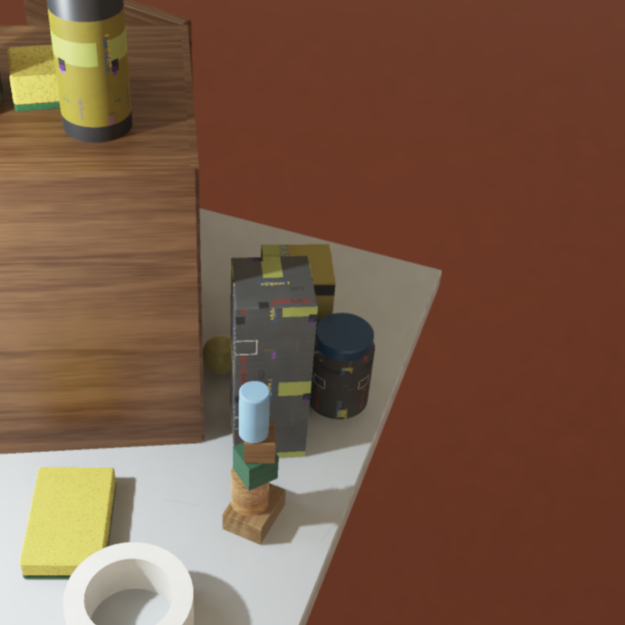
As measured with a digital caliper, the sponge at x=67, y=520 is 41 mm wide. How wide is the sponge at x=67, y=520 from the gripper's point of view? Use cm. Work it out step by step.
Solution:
True span = 4.1 cm (your figure)
There's nothing to calculate: the width is 4.1 cm.
